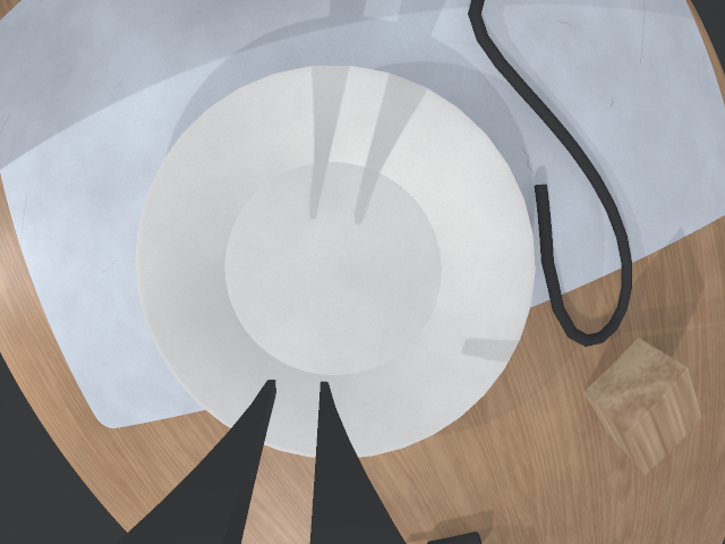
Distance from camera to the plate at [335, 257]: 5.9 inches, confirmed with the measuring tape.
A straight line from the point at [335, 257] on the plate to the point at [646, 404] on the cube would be 6 inches long.
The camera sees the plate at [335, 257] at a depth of 5.9 inches.
